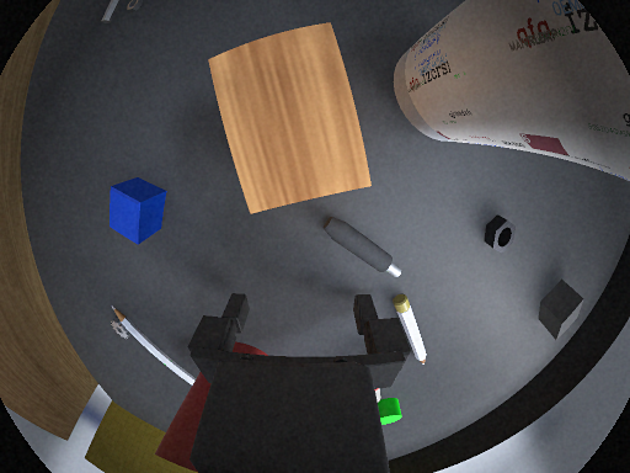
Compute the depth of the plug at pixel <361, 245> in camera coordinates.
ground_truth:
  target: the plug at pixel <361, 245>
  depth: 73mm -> 73mm
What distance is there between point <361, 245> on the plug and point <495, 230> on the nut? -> 60mm
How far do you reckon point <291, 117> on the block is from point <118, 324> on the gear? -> 171mm
